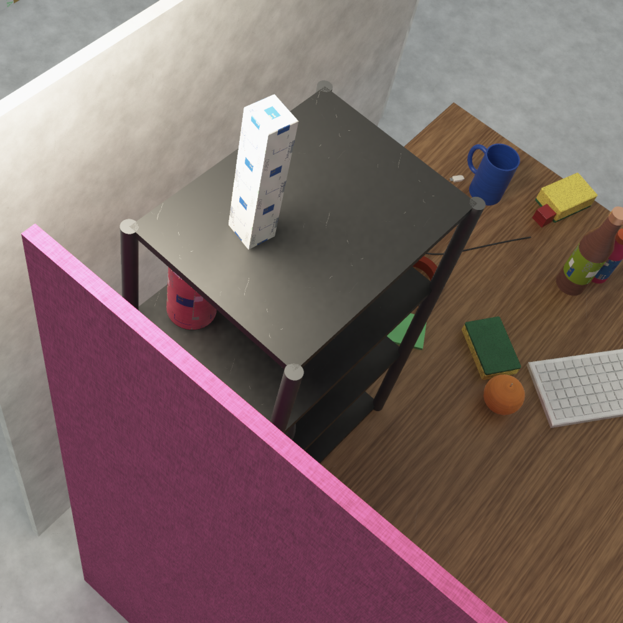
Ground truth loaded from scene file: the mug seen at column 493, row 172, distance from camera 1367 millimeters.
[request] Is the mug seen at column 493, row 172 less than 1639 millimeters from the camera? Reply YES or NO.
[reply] YES
